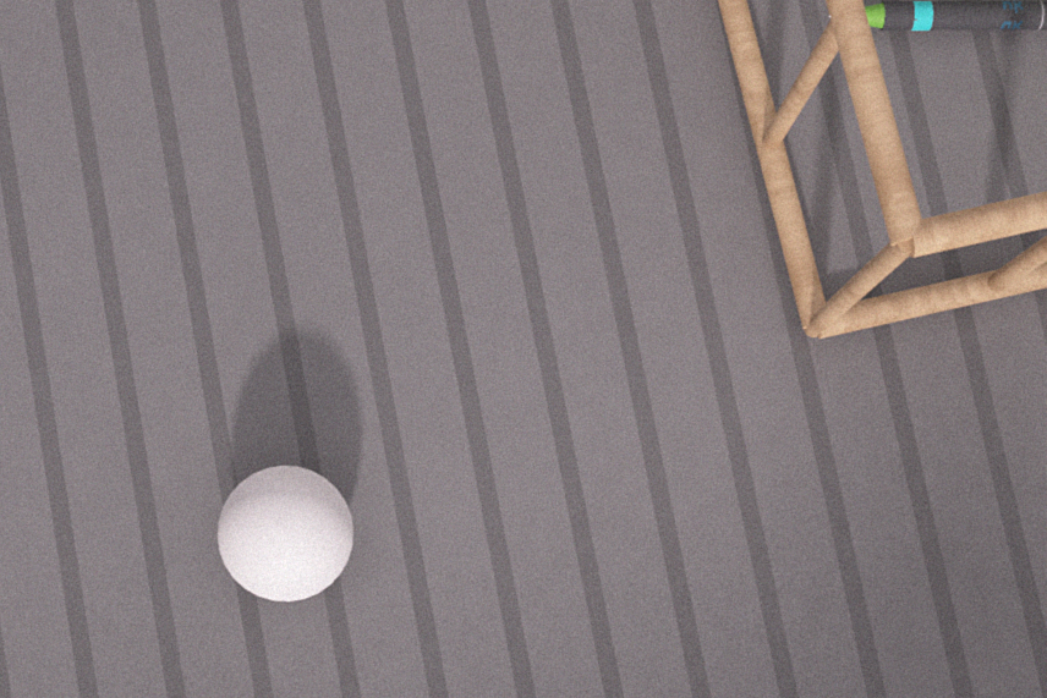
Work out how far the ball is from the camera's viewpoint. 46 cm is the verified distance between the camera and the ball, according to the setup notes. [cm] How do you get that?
Distance from the camera ≈ 46.0 cm (as stated)
No estimate is needed, so the answer is 46.0 cm.
